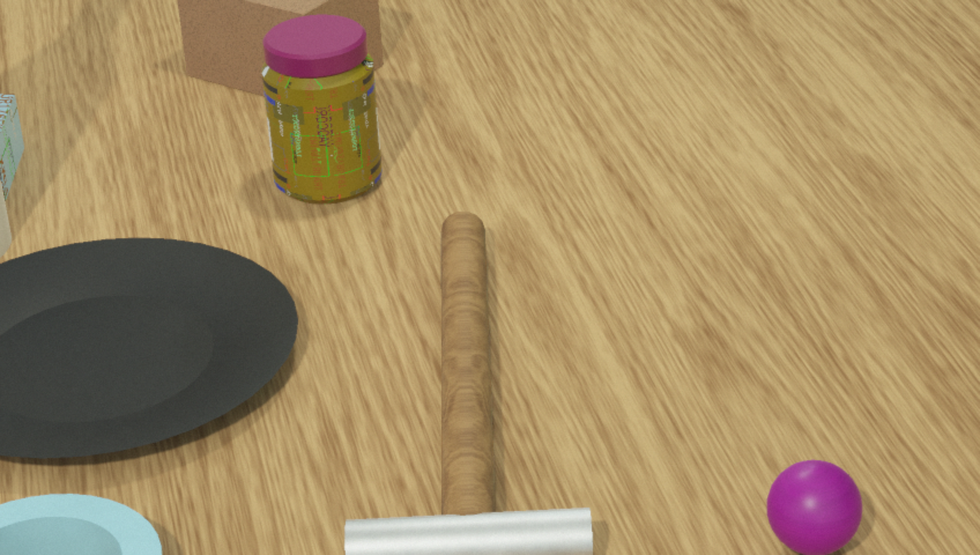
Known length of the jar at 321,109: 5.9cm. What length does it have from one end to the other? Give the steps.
True size = 5.9 cm, as given
No estimate is needed, so the answer is 5.9 cm.
